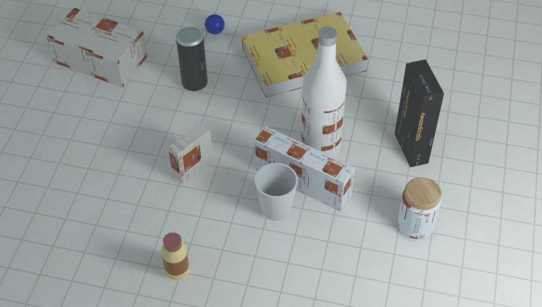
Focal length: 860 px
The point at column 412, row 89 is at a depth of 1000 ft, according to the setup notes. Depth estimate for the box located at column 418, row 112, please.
approx. 4.9 ft
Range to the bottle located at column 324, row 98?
approx. 4.8 ft
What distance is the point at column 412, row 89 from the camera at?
Roughly 4.9 ft. The 1000 ft figure must have the wrong number or unit.
